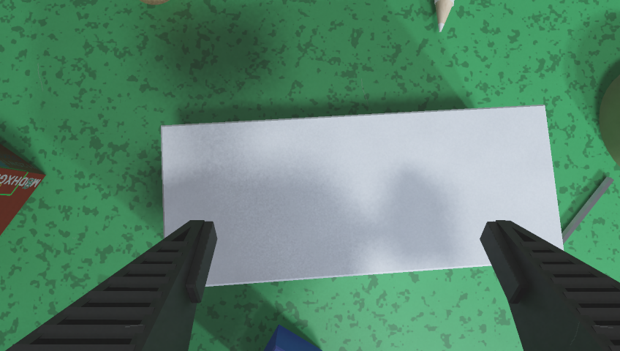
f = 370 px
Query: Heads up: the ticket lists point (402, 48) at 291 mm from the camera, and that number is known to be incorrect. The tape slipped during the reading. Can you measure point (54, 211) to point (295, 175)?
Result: 135 mm.
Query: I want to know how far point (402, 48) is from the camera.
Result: 209 mm.
